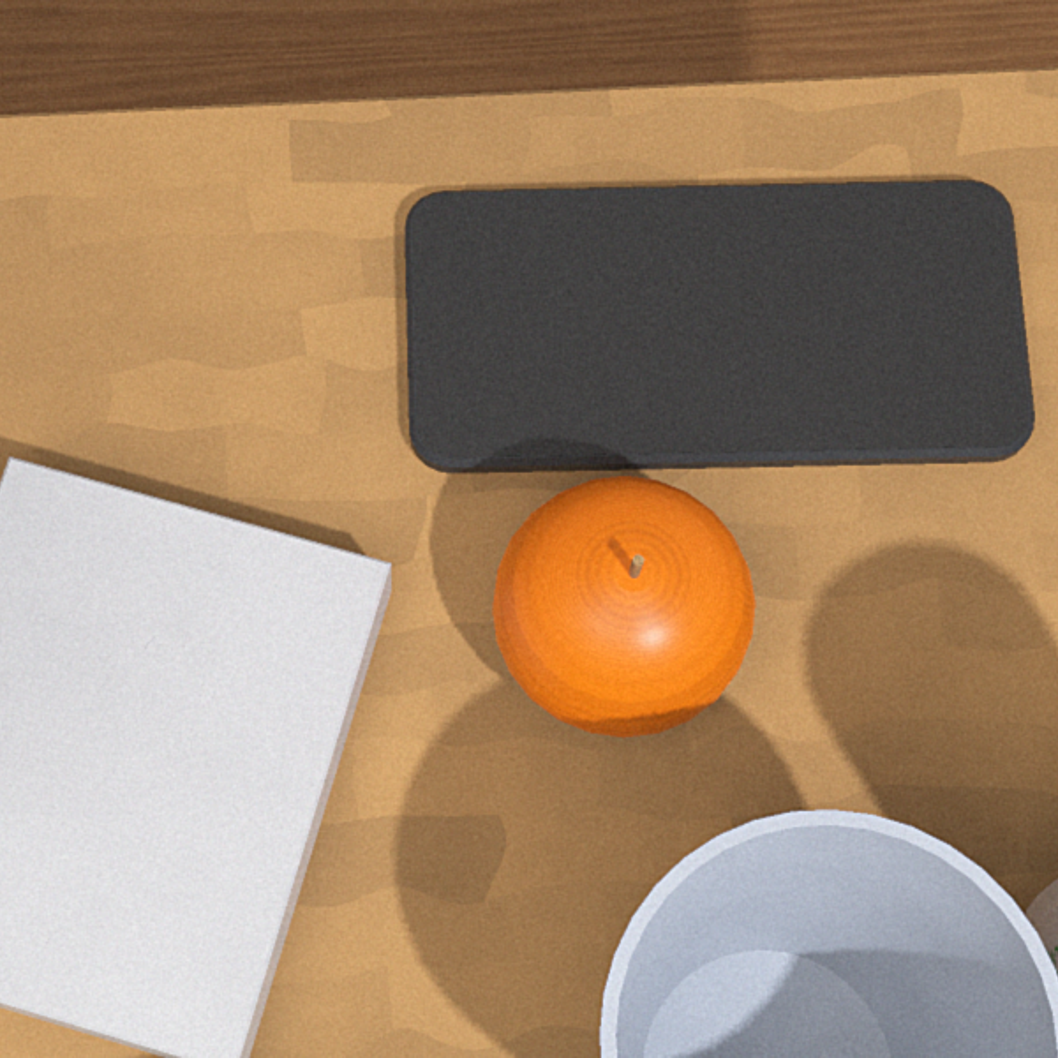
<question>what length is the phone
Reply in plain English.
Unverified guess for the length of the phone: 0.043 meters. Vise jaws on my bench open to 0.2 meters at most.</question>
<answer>Looks like 0.154 meters.</answer>
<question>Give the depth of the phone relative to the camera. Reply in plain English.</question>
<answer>Maybe 0.58 meters.</answer>
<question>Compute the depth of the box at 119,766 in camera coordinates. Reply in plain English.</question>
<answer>Around 0.531 meters.</answer>
